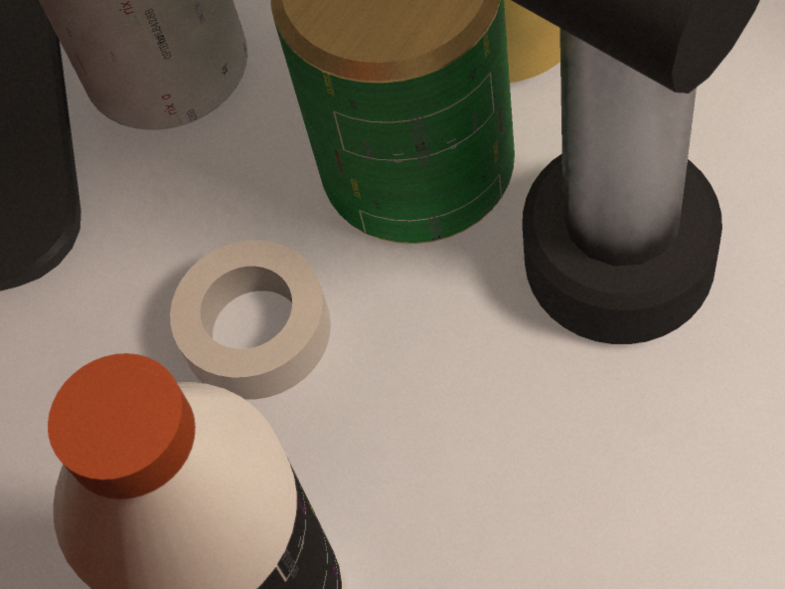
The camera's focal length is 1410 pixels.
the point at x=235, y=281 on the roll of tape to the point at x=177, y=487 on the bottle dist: 182 mm
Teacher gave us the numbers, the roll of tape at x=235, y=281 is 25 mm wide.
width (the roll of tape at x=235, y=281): 25 mm
